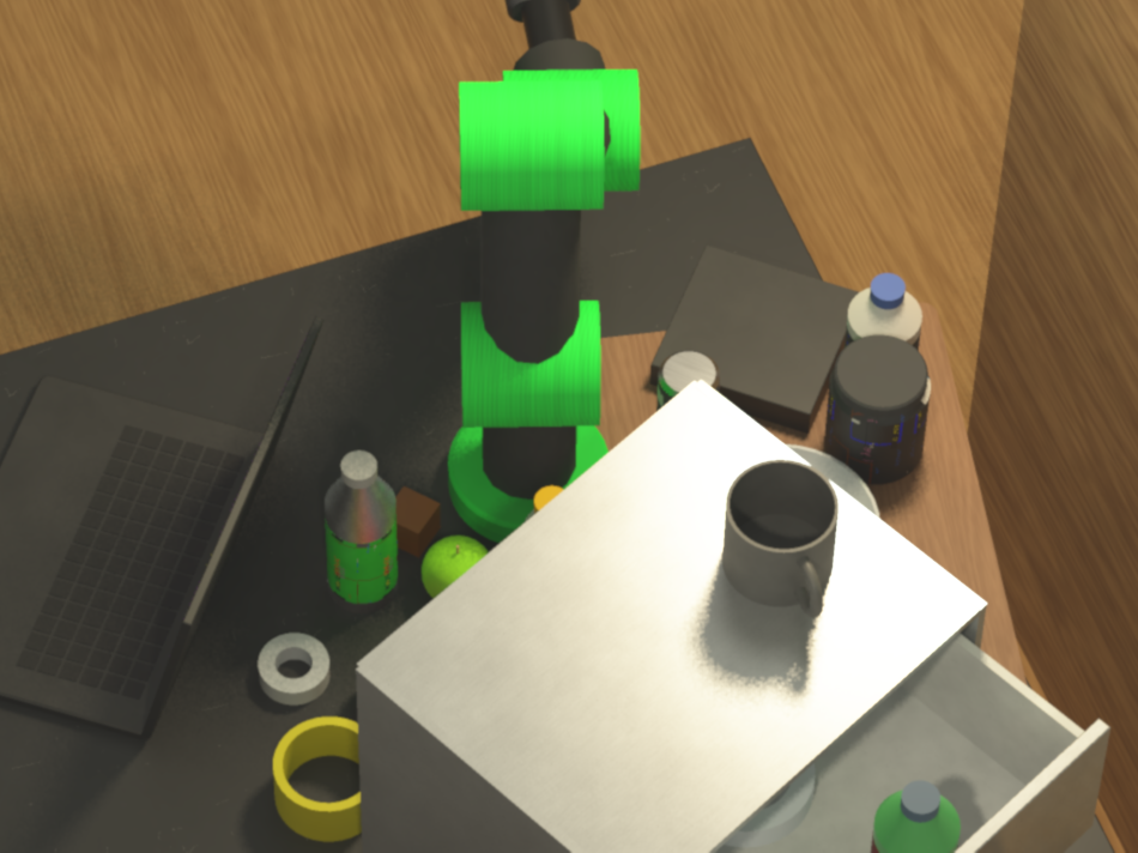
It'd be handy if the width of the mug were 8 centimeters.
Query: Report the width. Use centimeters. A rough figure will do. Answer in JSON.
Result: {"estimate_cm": 9}
